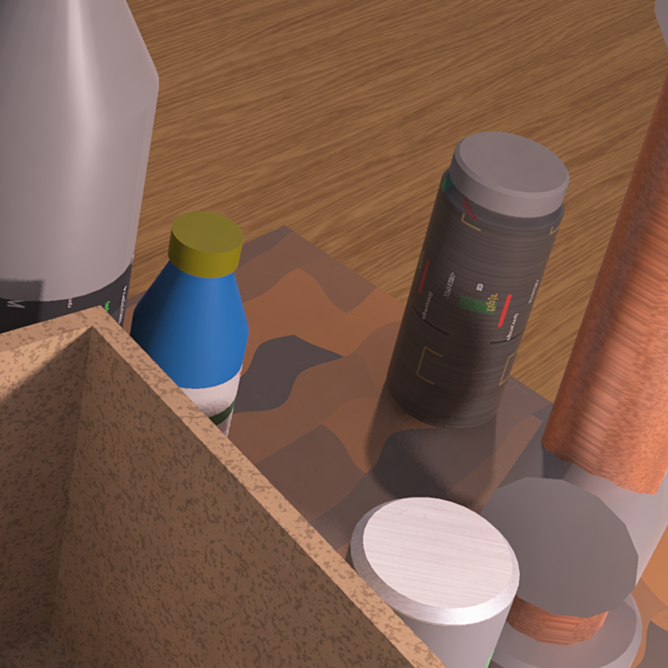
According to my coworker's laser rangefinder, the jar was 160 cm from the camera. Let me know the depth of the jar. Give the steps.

Distance ≈ 160.0 cm (from the question)
There's nothing to calculate: the depth is 160.0 cm.
